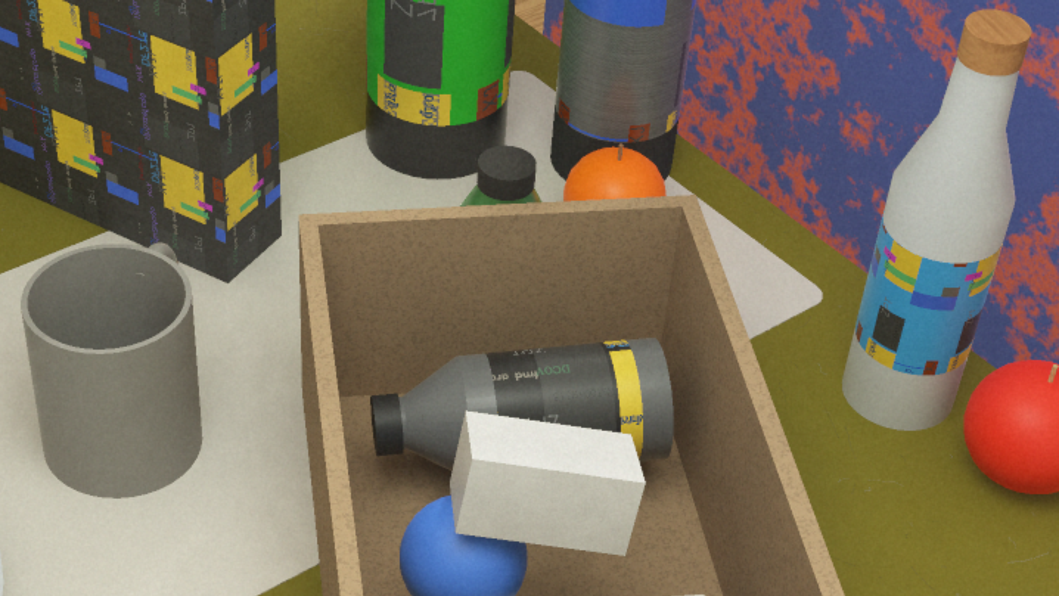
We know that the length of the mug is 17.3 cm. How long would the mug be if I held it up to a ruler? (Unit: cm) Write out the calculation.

Actual size = 17.3 cm, as given
There's nothing to calculate: the length is 17.3 cm.
